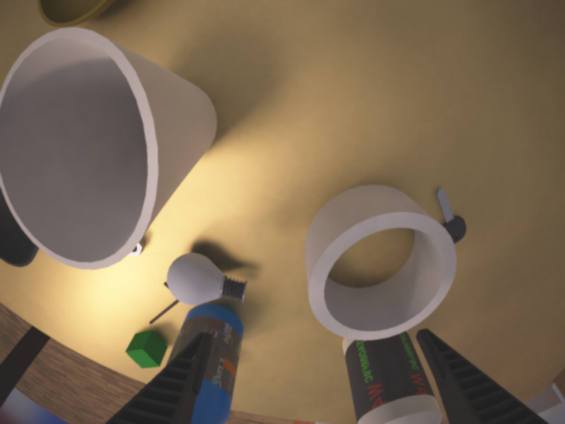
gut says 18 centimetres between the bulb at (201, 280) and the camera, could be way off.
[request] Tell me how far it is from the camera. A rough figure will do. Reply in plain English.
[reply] Seen from the camera, the bulb at (201, 280) lies at a depth of 17 centimetres.
